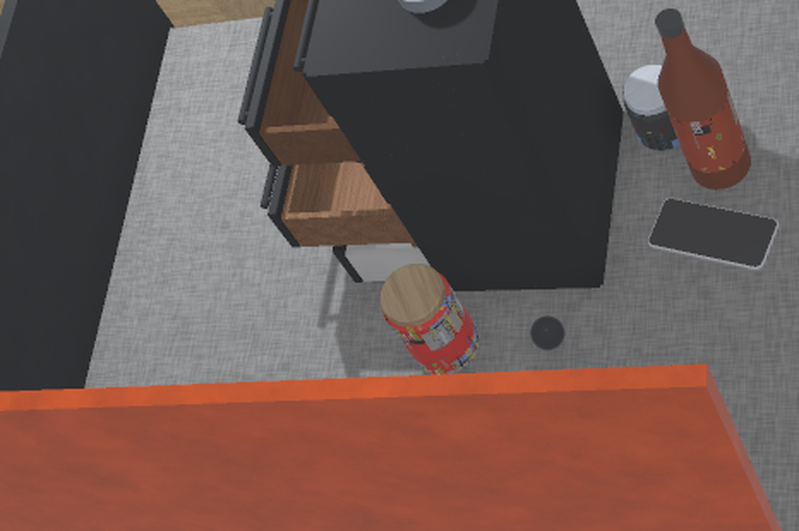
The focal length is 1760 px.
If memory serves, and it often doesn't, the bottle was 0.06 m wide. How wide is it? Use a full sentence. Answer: The width across the bottle works out to 0.07 m.
